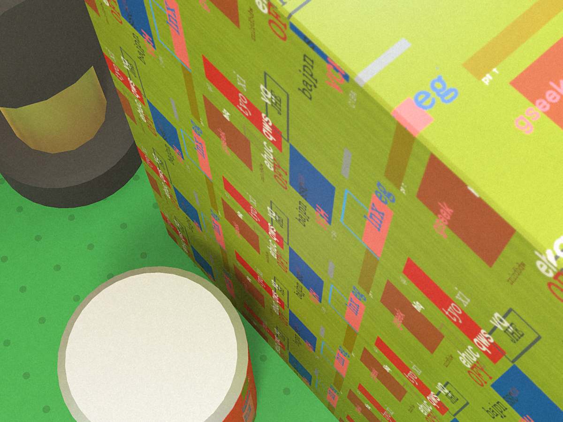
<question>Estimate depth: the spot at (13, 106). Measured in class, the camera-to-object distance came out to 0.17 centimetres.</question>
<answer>It looks closer to 37.2 centimetres, so I'd double-check that 0.17 centimetres.</answer>
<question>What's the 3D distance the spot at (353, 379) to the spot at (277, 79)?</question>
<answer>about 17.6 centimetres</answer>
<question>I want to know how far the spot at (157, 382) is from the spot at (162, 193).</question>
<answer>about 10.1 centimetres</answer>
